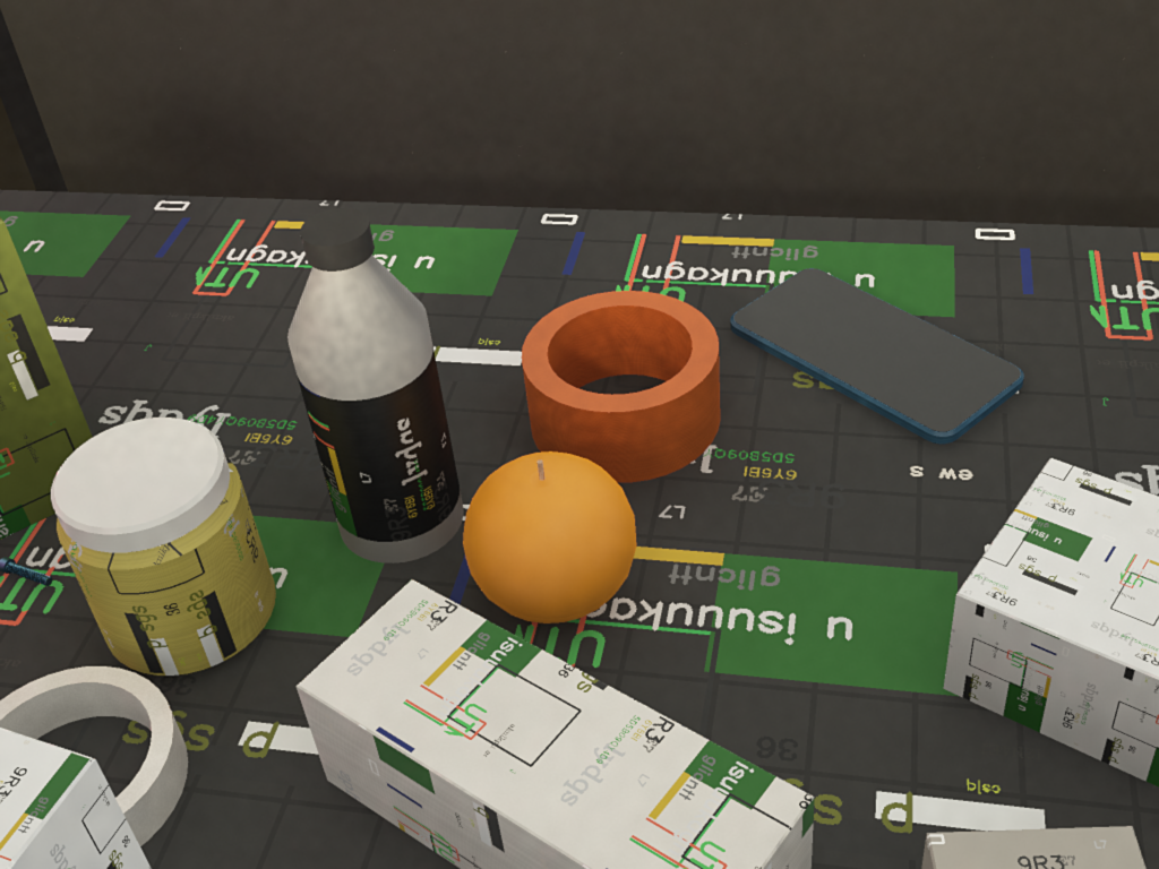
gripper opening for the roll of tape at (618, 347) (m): 0.1
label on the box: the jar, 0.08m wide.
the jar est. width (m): 0.08
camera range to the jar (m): 0.61
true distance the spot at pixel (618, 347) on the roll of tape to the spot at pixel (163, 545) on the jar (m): 0.29
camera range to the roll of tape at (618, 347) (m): 0.8
